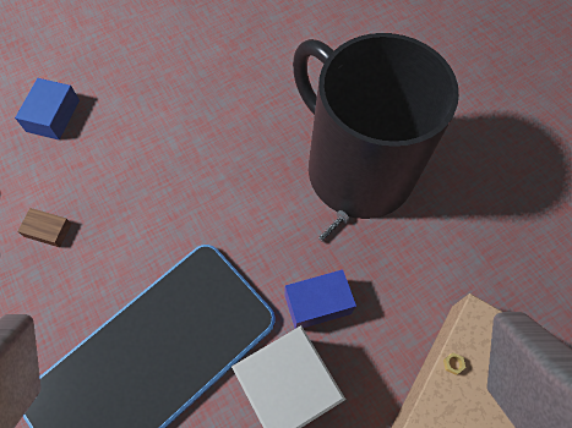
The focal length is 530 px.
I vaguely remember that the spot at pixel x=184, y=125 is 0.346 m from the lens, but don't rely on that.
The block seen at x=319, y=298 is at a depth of 0.327 m.
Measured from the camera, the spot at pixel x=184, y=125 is 0.399 m away.
